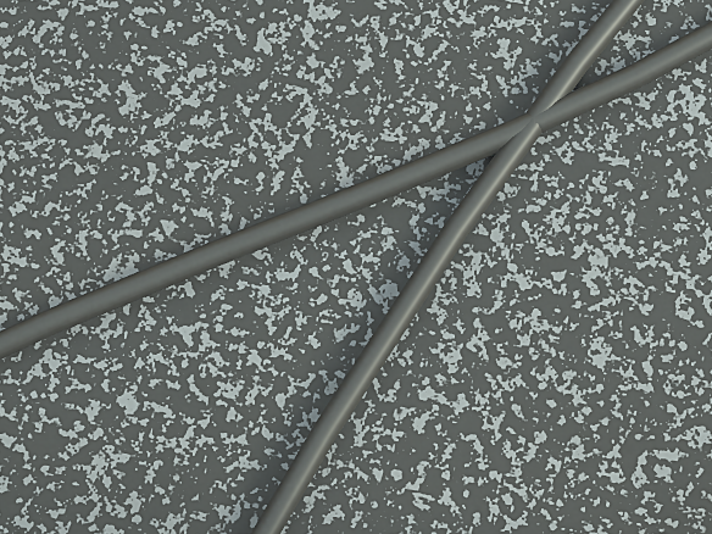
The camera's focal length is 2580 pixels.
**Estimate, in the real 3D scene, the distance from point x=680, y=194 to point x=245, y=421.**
about 0.086 m

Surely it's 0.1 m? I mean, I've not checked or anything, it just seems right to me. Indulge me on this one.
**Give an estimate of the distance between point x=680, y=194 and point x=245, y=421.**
about 0.086 m

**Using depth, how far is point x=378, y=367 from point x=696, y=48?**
about 0.08 m

